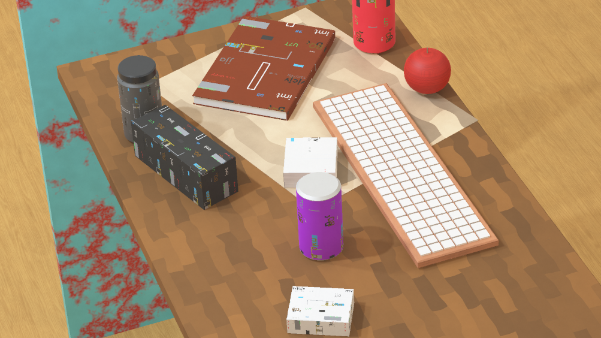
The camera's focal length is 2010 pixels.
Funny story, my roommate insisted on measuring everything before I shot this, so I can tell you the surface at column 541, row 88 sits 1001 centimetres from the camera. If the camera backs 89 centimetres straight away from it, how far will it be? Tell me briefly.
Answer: It works out to 1090 centimetres.
